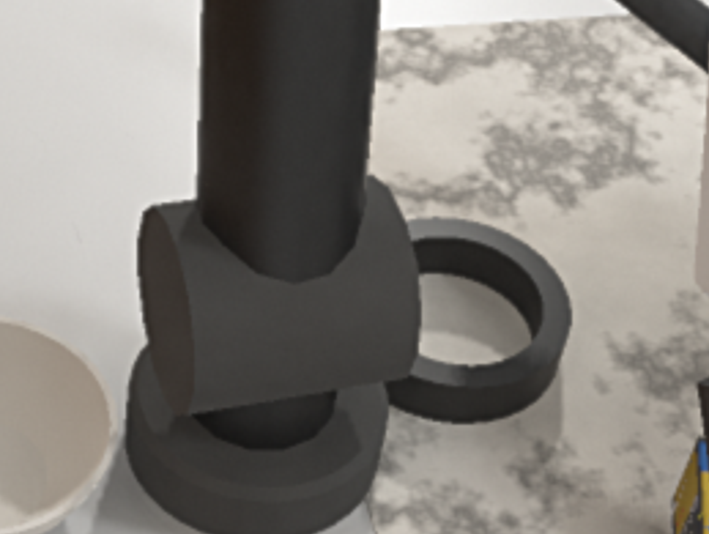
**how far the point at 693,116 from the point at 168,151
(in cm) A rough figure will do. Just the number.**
26

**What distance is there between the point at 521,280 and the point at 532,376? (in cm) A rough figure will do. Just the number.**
6

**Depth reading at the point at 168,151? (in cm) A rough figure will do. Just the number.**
94

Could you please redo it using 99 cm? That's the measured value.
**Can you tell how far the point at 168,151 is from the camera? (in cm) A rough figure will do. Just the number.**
99

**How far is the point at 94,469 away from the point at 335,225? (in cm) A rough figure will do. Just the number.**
15

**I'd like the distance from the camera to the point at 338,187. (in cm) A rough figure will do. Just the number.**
74

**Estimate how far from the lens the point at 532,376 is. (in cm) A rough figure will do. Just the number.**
88

